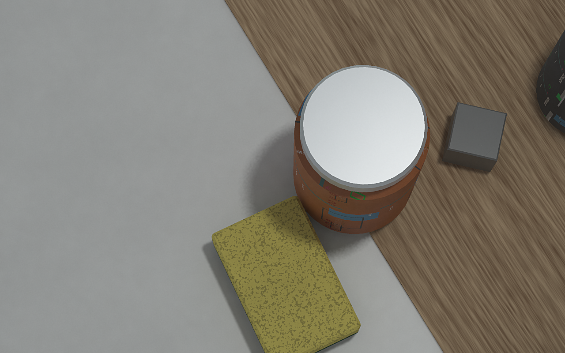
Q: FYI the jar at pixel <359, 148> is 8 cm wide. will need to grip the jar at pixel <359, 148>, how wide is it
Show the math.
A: Actual size ≈ 8.0 cm (your figure)
So the width is 8.0 cm.
